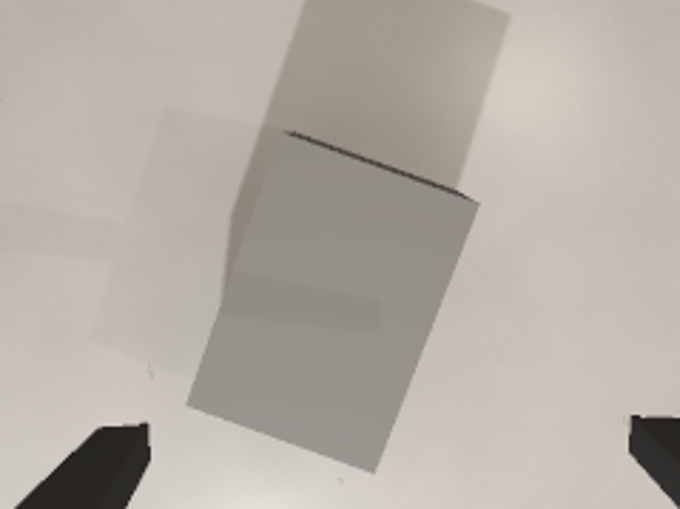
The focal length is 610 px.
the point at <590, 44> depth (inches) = 6.5
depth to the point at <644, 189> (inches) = 6.8
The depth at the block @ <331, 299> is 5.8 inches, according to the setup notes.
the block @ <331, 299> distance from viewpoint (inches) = 5.8
